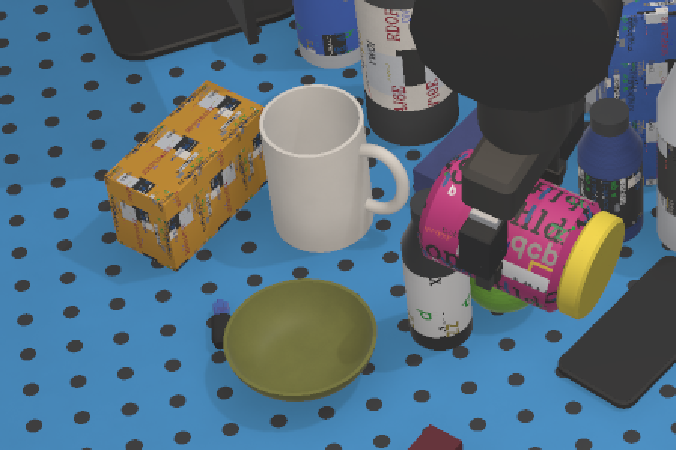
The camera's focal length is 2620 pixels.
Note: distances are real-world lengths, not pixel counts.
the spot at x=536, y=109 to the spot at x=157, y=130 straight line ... 0.7 m.
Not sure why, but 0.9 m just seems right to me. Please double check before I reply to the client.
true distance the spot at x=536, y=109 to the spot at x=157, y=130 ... 0.7 m.
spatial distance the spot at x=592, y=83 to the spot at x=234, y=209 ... 0.8 m.
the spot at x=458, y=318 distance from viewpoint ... 2 m.
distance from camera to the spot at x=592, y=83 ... 1.4 m.
